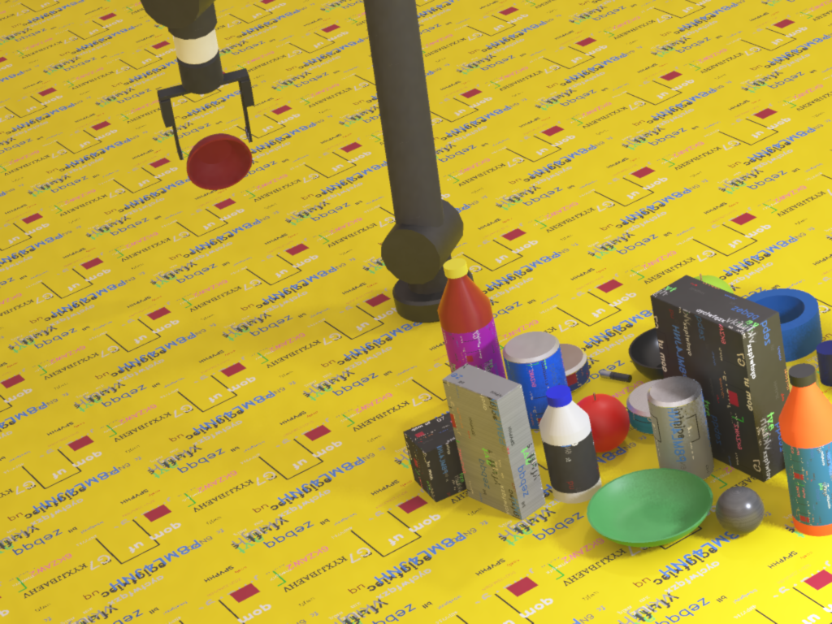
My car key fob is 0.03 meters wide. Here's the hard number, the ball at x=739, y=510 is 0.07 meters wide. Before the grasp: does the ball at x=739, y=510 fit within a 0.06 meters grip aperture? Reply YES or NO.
NO.
